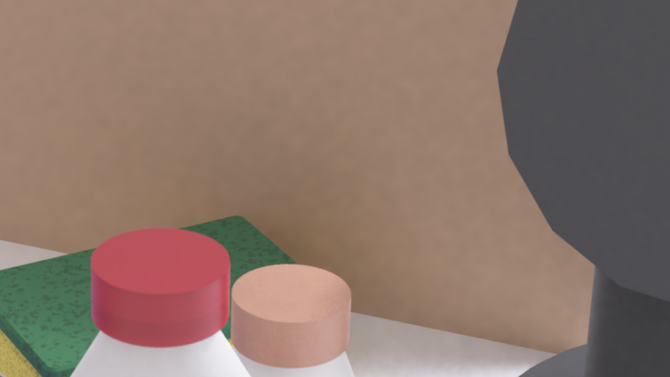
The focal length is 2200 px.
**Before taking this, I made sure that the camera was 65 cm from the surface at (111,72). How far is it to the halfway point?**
32.5 cm

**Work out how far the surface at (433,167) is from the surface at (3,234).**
14.6 cm

